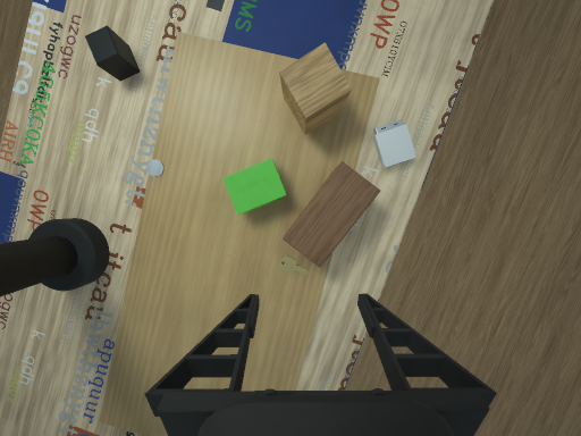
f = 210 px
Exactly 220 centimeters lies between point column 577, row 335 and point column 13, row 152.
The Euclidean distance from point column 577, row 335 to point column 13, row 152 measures 220 centimeters.
